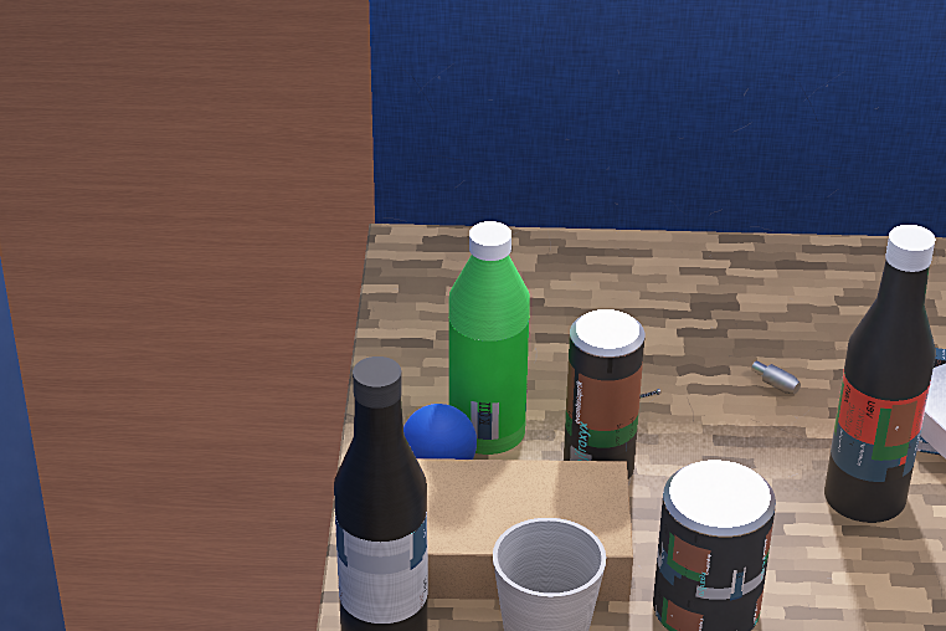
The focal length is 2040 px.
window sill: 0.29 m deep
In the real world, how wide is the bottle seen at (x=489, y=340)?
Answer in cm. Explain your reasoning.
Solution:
Depth ≈ 148.4 cm
Opposite edges: (450, 337), (528, 337)
Size in the image = 528 - 450 = 78 px
Real size = depth × size in the image / focal length = 148.4 × 78 / 2040 = 5.7 cm
